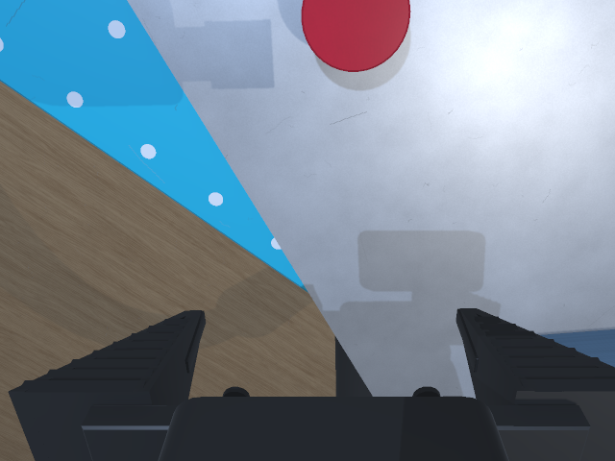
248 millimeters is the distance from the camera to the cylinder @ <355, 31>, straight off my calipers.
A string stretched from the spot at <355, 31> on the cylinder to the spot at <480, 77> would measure 83 millimeters.
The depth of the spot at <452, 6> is 272 millimeters.
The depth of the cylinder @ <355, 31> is 248 millimeters.
